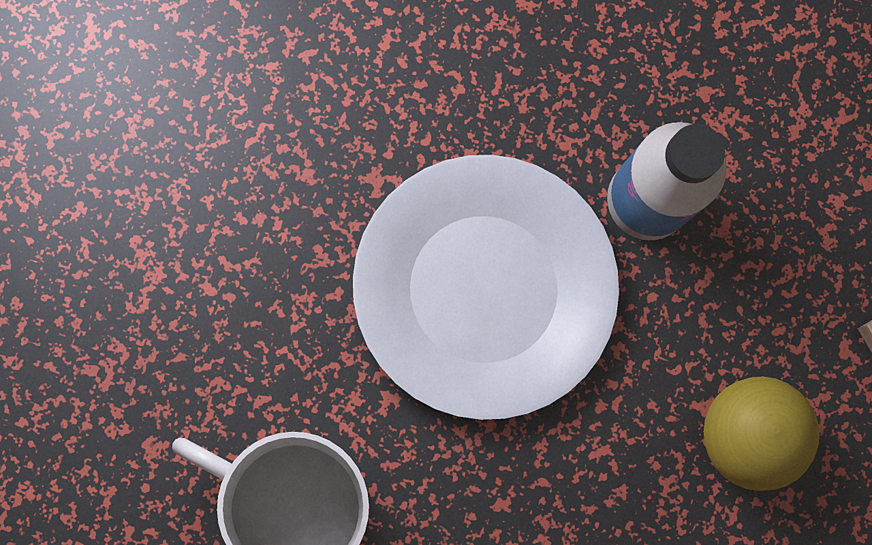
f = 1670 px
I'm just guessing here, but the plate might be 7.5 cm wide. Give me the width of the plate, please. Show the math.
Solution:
Depth ≈ 99.3 cm
Edges: (360, 245), (612, 329)
Size in pixels = sqrt((612 - 360)^2 + (329 - 245)^2) = 266 px
Physical size = depth * size in pixels / focal length = 99.3 * 266 / 1670 = 15.8 cm
